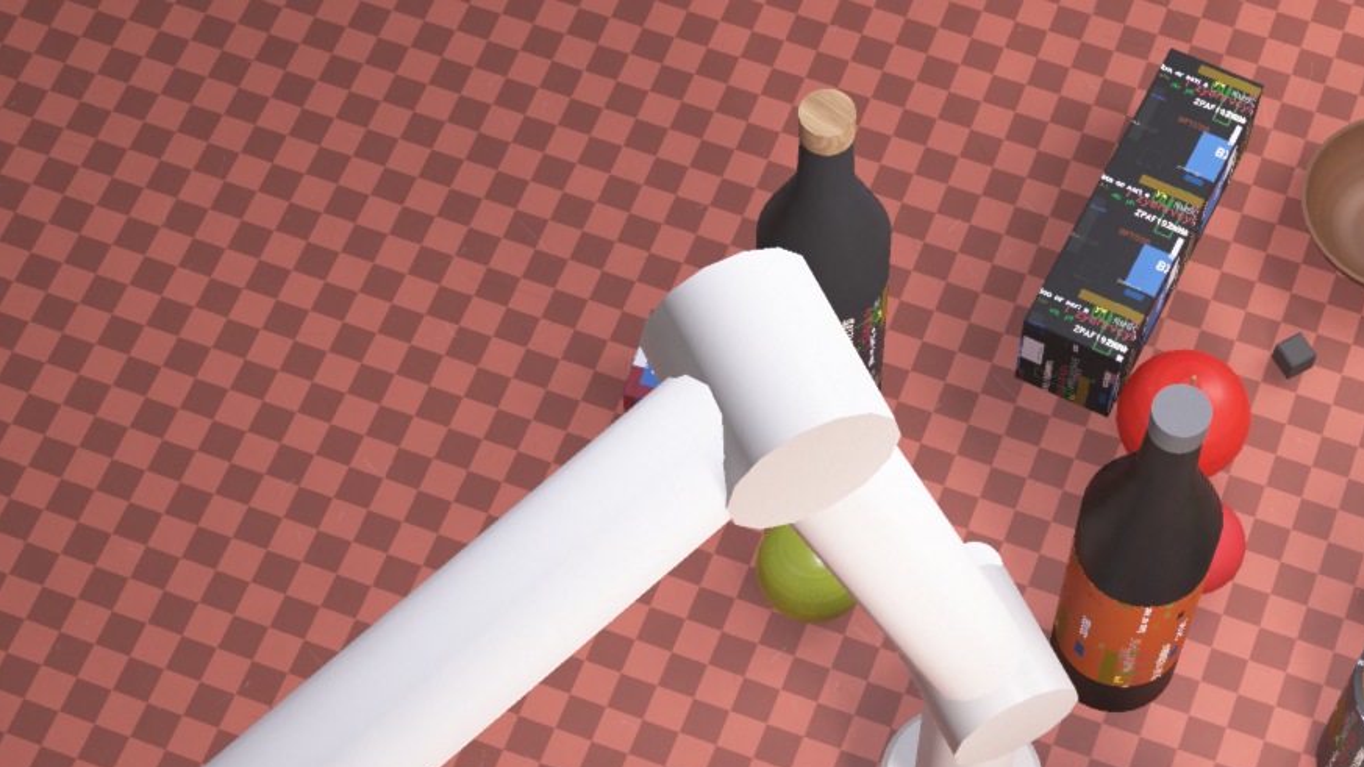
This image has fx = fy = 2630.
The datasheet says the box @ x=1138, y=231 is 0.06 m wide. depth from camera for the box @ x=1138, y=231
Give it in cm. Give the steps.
Real size = 6.0 cm (as stated)
Edge pixels: (1086, 204), (1189, 257)
Size in the image = √((1189 − 1086)² + (257 − 204)²) = 116 px
Distance from the camera = focal length × real size ÷ size in the image = 2630 × 6.0 ÷ 116 = 136.0 cm
